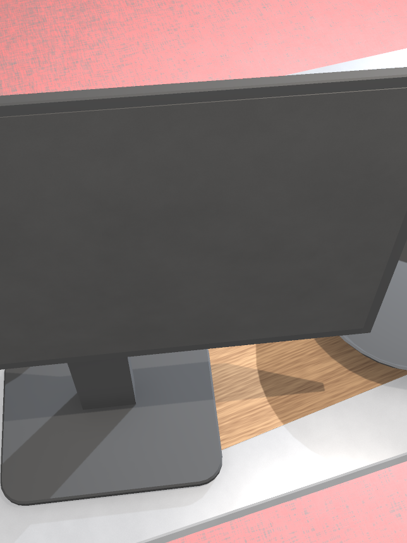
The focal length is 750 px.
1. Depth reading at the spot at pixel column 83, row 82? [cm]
232.6 cm
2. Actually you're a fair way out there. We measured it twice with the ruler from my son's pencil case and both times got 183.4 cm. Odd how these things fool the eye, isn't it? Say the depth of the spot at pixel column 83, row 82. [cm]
183.4 cm
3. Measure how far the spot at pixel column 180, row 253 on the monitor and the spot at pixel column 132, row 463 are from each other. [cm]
23 cm
